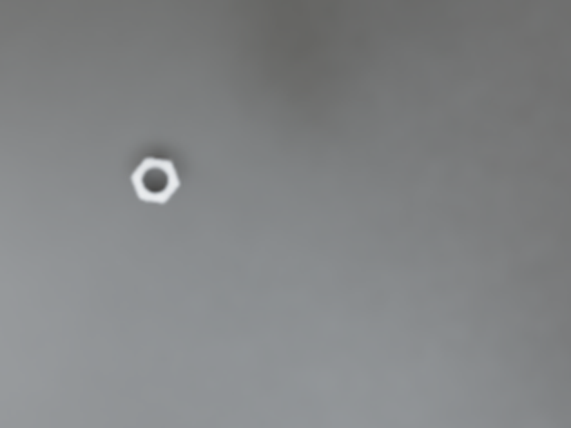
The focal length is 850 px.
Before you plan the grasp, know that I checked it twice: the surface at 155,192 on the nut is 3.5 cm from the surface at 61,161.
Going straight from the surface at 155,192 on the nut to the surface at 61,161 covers 3.5 cm.
